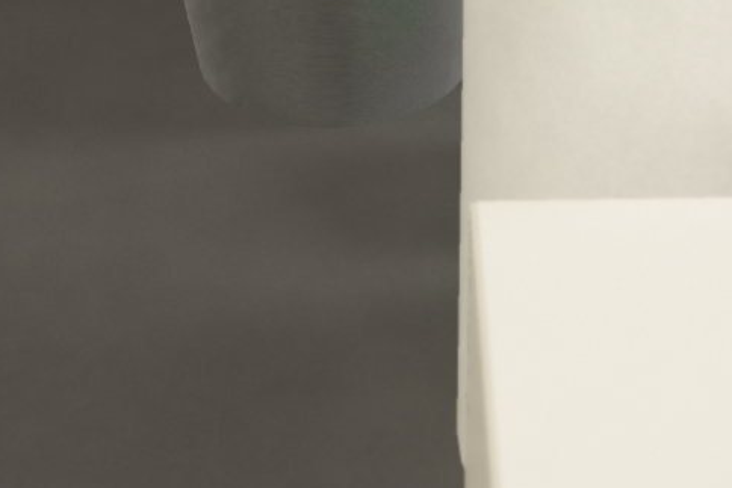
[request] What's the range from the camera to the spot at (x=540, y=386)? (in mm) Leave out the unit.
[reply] 186
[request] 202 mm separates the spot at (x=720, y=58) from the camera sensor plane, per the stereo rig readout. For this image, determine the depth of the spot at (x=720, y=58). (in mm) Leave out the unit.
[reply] 202
